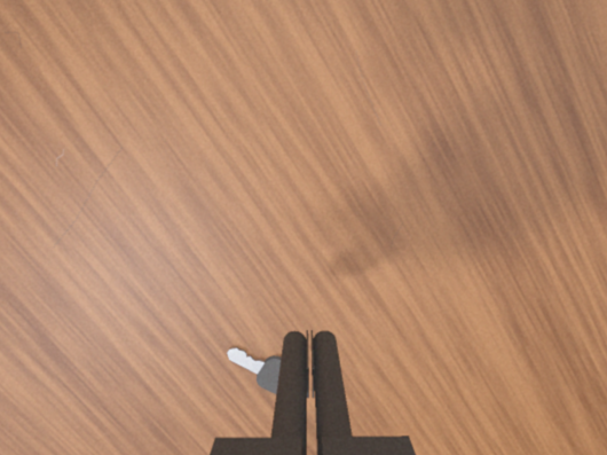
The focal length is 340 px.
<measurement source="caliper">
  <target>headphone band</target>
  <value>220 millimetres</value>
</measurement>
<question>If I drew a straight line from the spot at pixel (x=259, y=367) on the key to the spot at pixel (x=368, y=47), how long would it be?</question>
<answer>About 179 millimetres.</answer>
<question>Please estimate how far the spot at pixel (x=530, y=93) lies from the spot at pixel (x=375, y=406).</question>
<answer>About 198 millimetres.</answer>
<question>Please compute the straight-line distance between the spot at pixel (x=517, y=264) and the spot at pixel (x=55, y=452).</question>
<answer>About 291 millimetres.</answer>
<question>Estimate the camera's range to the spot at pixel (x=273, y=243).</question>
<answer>About 182 millimetres.</answer>
